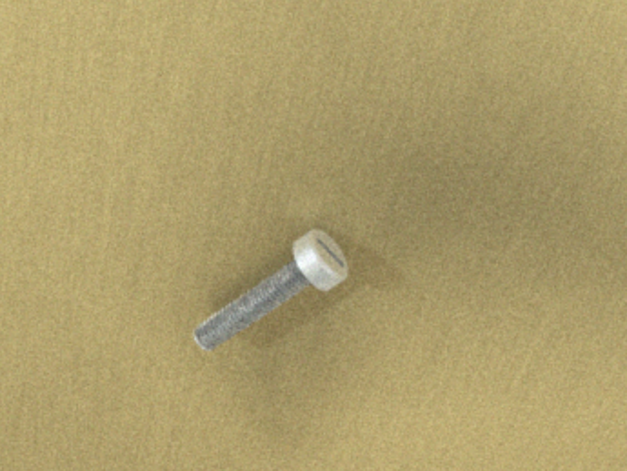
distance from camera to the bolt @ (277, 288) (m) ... 0.109
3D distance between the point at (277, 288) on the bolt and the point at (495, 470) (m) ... 0.05
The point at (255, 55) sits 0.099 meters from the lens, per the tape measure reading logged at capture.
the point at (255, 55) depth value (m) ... 0.099
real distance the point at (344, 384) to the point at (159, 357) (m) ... 0.027
